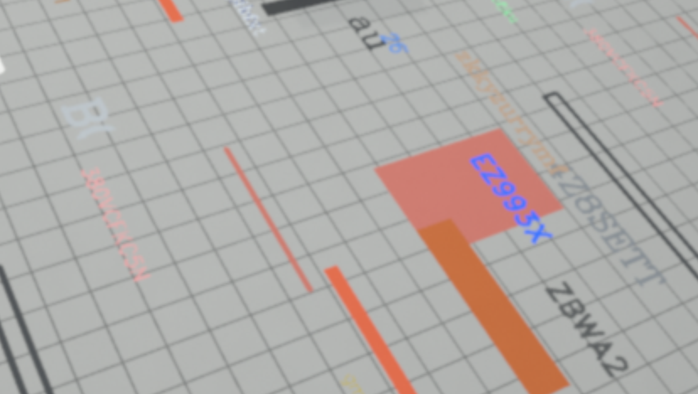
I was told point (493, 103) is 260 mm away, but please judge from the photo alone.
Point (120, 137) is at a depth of 227 mm.
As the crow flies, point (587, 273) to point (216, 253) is 89 mm.
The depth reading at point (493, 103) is 253 mm.
